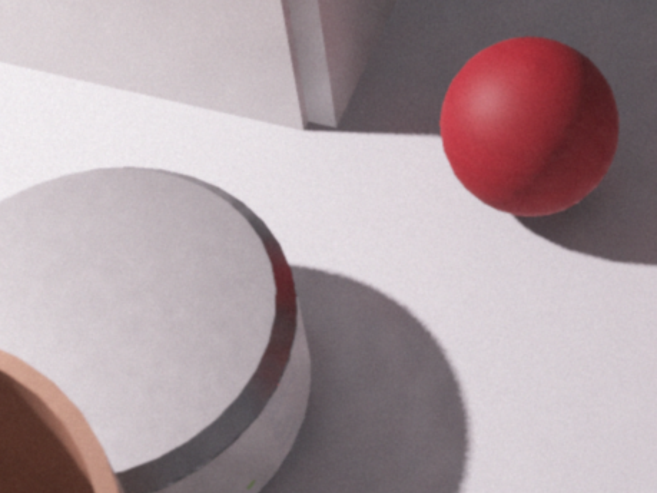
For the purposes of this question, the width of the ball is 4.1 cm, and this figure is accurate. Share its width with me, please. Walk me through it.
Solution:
True span ≈ 4.1 cm (your figure)
There's nothing to calculate: the width is 4.1 cm.
